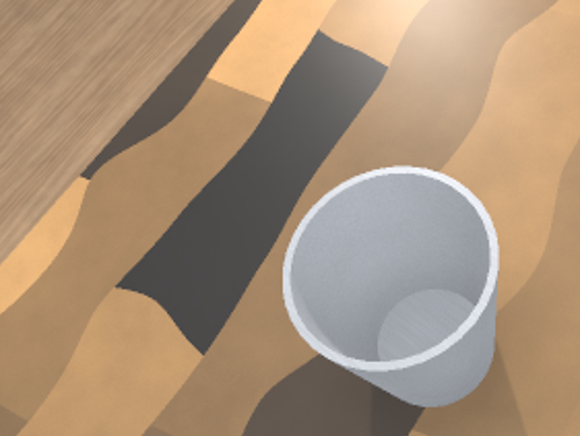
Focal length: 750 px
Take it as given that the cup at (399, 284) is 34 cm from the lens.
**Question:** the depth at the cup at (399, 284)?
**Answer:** In camera coordinates, the cup at (399, 284) has a depth of 34 cm.

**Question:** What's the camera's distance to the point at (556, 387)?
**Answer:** The depth at the point at (556, 387) is 30.9 cm.

